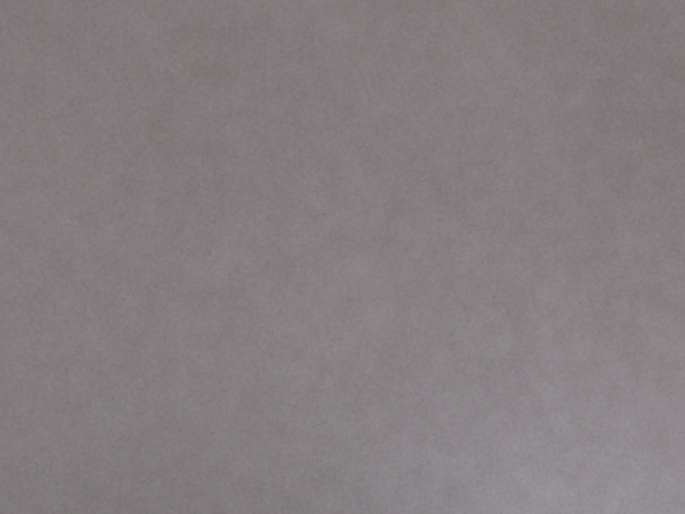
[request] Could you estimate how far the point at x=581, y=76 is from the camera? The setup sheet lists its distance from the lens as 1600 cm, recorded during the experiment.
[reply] Roughly 44.6 cm. The 1600 cm figure must have the wrong number or unit.
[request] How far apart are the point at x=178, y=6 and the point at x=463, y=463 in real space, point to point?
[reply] roughly 14 cm
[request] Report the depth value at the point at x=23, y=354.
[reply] roughly 47.3 cm
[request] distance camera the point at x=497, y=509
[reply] roughly 48.8 cm
